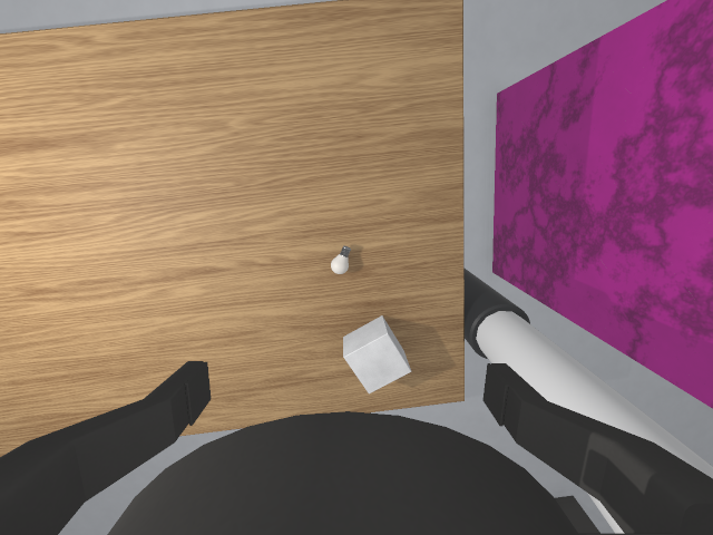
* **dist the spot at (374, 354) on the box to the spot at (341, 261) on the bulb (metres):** 0.13
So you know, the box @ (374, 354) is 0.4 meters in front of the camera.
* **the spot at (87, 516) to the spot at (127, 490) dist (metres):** 0.239
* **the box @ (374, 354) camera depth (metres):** 0.4
